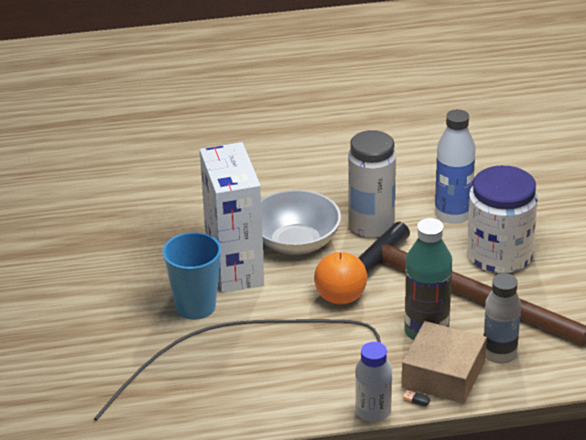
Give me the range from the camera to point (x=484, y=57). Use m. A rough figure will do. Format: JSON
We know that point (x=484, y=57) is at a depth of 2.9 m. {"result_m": 2.9}
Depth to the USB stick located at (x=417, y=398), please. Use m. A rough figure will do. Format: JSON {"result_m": 2.2}
